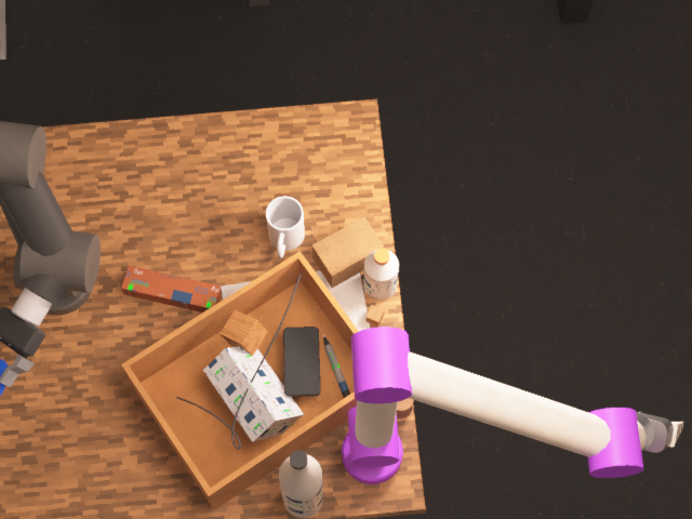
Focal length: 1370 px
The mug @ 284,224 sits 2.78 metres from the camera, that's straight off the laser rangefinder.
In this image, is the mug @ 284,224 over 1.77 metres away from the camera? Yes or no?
Yes
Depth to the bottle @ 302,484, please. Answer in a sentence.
The camera sees the bottle @ 302,484 at a depth of 2.36 metres.
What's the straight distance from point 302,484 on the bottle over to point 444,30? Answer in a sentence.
The vector from point 302,484 on the bottle to point 444,30 has a length of 1.97 metres.
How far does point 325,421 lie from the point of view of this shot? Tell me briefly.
In camera coordinates, point 325,421 has a depth of 2.53 metres.
